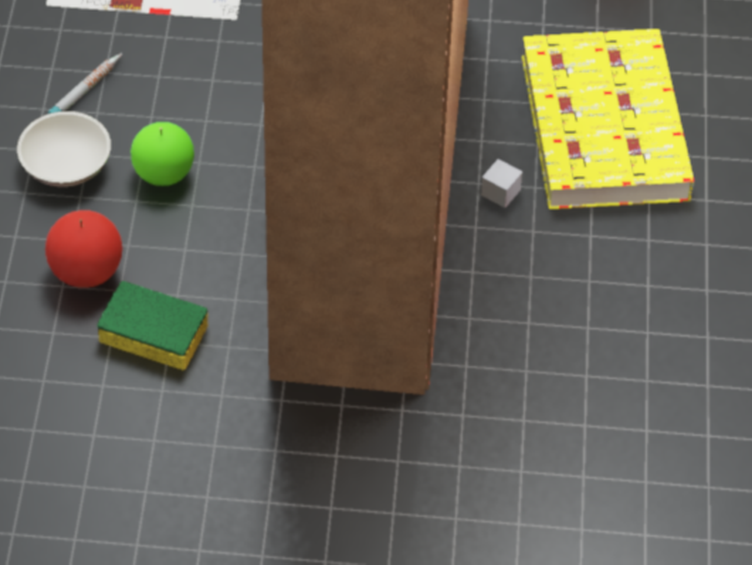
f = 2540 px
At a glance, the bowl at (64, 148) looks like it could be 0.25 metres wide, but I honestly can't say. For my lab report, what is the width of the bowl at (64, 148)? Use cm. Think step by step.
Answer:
Distance ≈ 263.1 cm
Opposite edges: (19, 149), (108, 149)
Span in pixels = 108 − 19 = 89 px
Actual span = distance × span in pixels / focal length = 263.1 × 89 / 2540 = 9.2 cm
